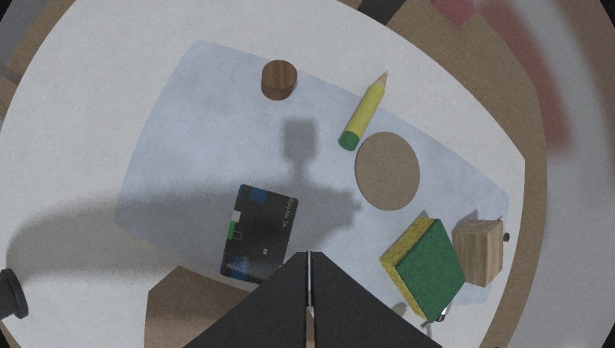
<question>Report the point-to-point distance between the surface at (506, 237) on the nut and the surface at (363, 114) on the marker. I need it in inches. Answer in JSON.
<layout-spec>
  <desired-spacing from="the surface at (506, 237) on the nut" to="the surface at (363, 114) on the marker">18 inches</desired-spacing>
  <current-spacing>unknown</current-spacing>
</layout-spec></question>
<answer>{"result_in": 14.7}</answer>
